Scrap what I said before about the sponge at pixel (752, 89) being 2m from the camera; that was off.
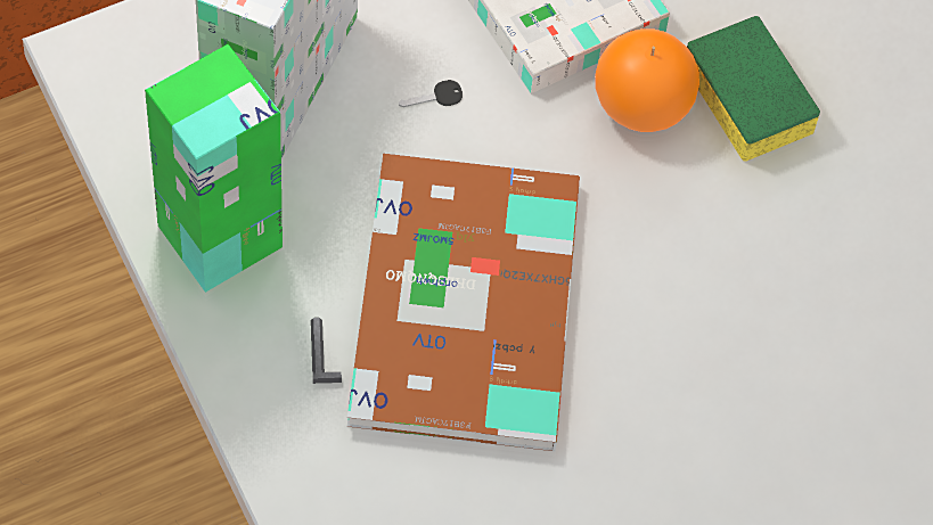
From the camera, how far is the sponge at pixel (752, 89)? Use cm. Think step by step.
Actual span ≈ 7.3 cm
Endpoints: (712, 112), (789, 63)
Span in pixels = sqrt((789 - 712)^2 + (112 - 63)^2) = 91 px
Focal length ≈ 2640 px
Depth = focal length * actual span / span in pixels = 2640 * 7.3 / 91 = 211.8 cm
